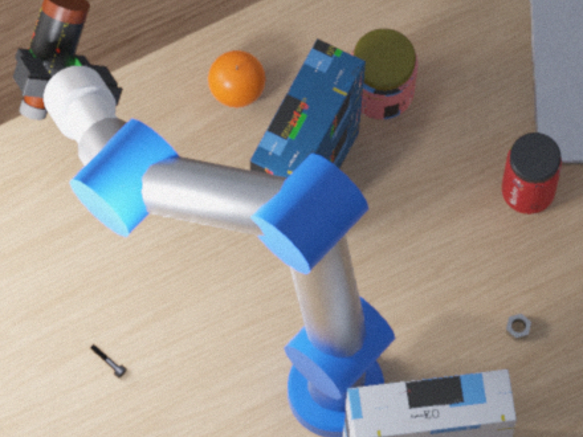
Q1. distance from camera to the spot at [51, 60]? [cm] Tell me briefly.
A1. The depth is 420cm.

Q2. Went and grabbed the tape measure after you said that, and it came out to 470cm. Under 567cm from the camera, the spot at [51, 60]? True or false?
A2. True.

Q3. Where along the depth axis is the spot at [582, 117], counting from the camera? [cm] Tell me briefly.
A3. 507cm from the camera.

